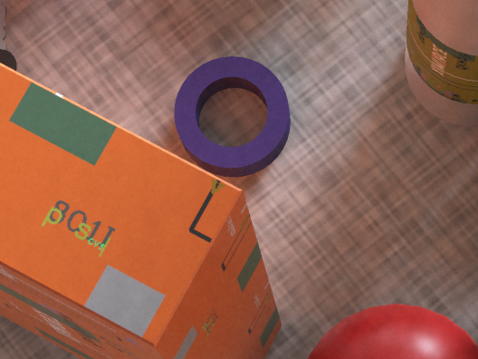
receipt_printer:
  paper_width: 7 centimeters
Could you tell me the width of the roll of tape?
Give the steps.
Depth ~ 89.3 cm
Endpoints: (177, 132), (287, 101)
Span in the image = sqrt((287 - 177)**2 + (132 - 101)**2) = 114 px
Focal length ~ 2020 px
Physical span = depth * span in the image / focal length = 89.3 * 114 / 2020 = 5.0 cm
